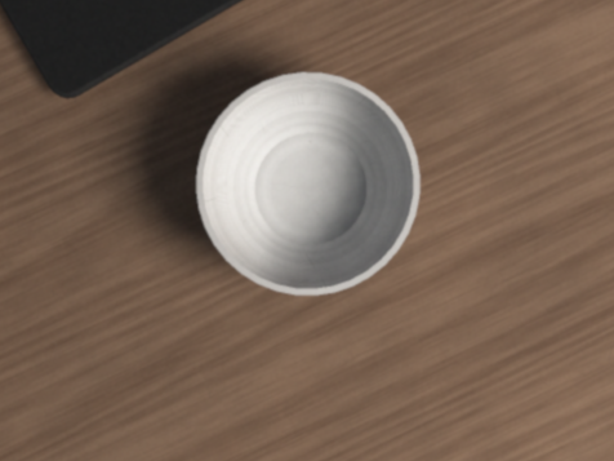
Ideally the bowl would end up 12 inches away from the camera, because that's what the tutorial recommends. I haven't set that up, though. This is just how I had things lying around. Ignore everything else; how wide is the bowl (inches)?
I'd estimate 4.1 inches.

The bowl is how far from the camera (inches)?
Its depth is about 28.5 inches.

